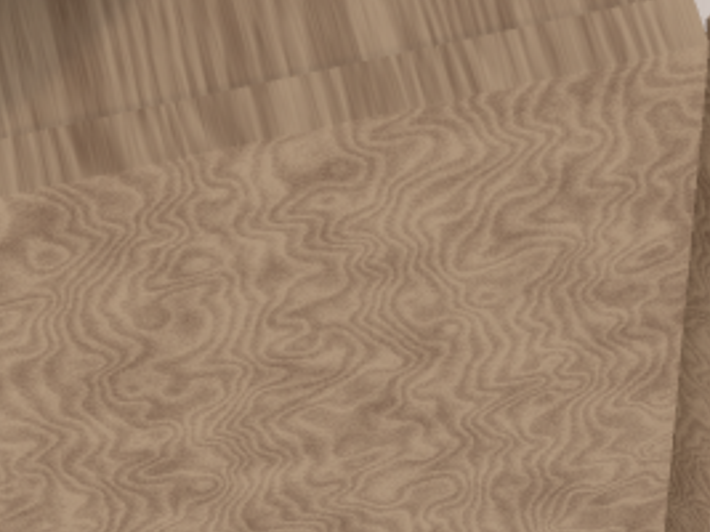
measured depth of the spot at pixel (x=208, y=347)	67.5cm
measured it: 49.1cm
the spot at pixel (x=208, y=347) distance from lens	49.1cm
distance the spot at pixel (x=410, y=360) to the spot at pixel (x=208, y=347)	3.3cm
